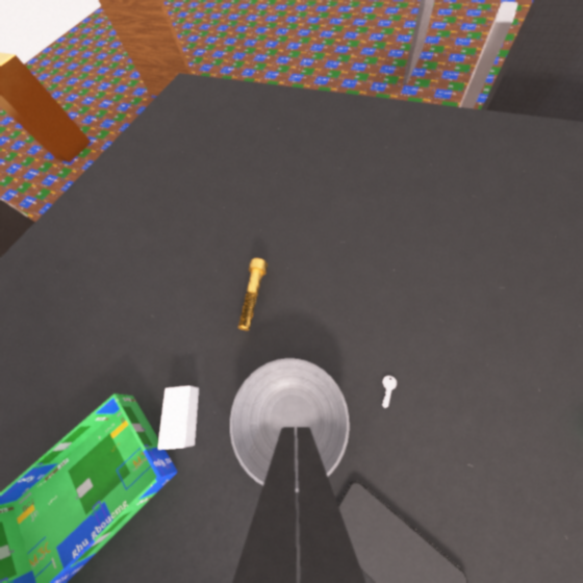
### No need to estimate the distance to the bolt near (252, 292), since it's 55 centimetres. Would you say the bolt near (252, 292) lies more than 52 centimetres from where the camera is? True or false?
True

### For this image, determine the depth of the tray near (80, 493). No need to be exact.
The depth is 46 centimetres.

